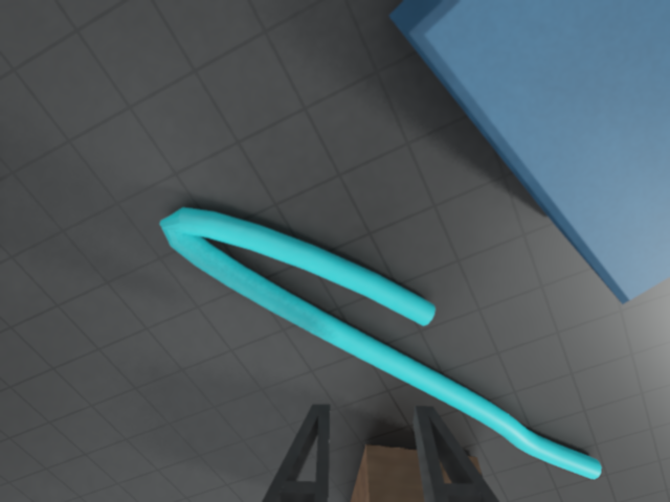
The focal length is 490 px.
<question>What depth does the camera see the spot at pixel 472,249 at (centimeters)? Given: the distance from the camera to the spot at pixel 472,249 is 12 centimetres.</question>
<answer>12 cm</answer>
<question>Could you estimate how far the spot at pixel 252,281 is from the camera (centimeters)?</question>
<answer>about 11.9 cm</answer>
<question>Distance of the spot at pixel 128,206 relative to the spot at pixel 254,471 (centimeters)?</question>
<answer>about 9.9 cm</answer>
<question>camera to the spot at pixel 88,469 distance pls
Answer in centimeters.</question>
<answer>about 16.3 cm</answer>
